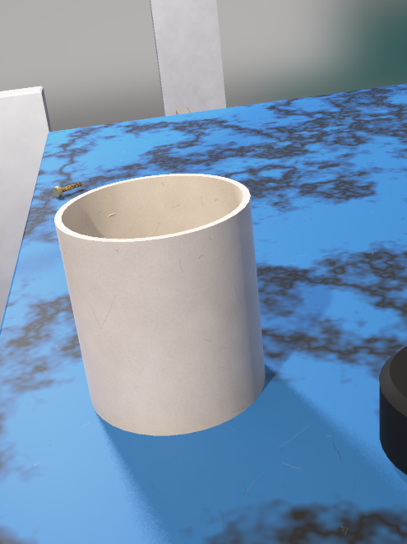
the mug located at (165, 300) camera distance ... 29.6 cm
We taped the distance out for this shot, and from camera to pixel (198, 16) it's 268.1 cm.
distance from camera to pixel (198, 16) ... 268.1 cm
